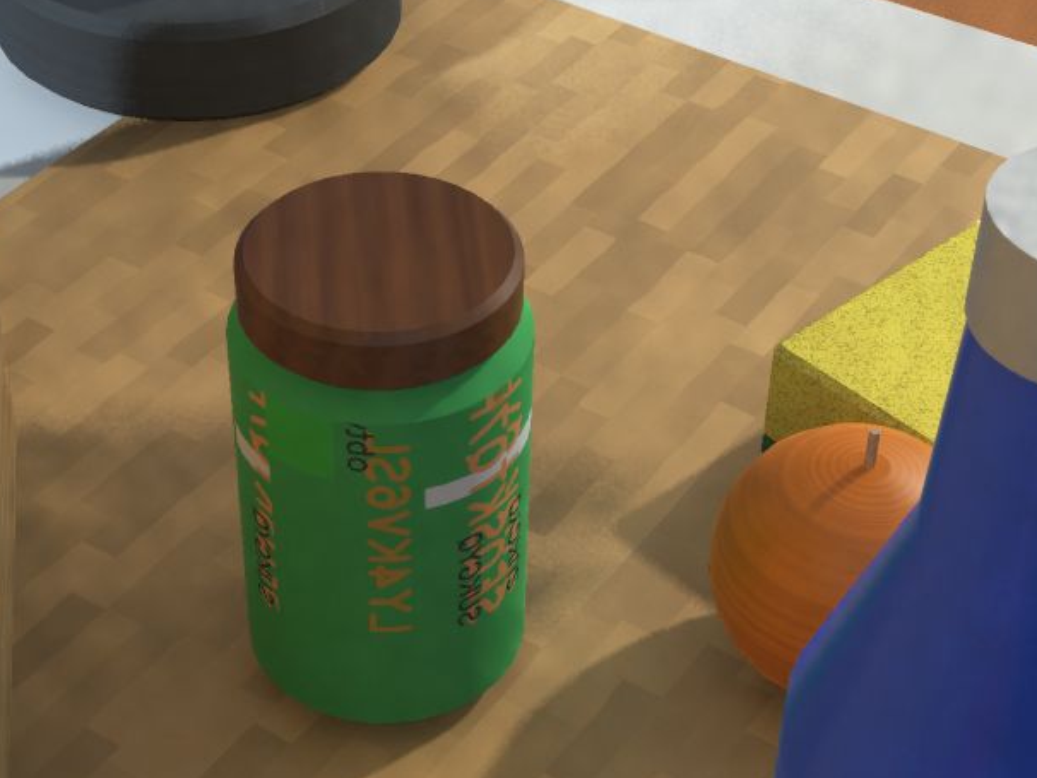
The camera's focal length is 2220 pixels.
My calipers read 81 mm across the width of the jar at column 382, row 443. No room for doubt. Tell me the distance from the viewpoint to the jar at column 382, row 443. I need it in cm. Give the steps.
Actual span ≈ 8.1 cm (given)
Edges: (235, 447), (529, 447)
Span in the image = 529 - 235 = 294 px
Depth = focal length × actual span / span in the image = 2220 × 8.1 / 294 = 61.2 cm
